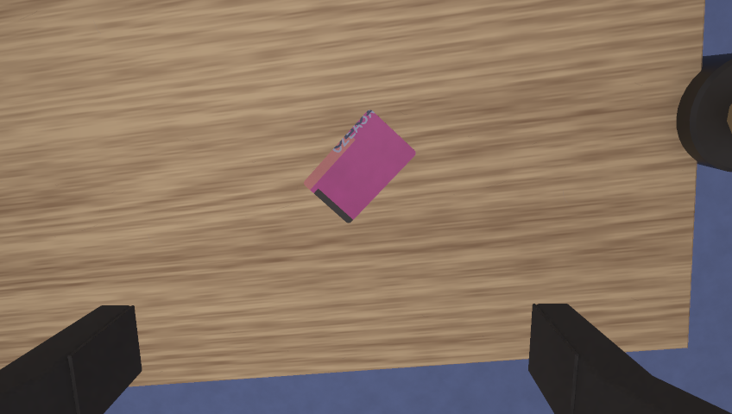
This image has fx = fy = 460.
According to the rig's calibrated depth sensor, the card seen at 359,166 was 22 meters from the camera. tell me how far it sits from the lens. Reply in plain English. 22 meters can't be right. It looks like about 0.387 meters.
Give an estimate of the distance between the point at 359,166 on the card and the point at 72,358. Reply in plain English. roughly 0.312 meters
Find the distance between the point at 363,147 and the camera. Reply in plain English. The camera is 0.382 meters from the point at 363,147.
